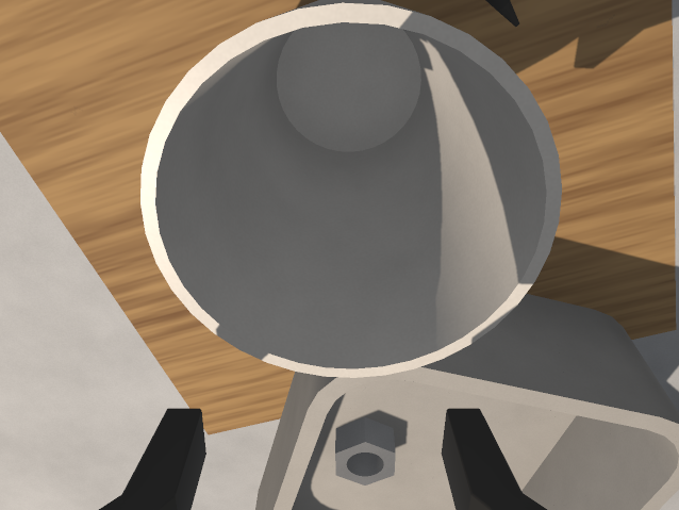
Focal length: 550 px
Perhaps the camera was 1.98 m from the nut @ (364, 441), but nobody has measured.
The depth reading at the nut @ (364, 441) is 0.289 m.
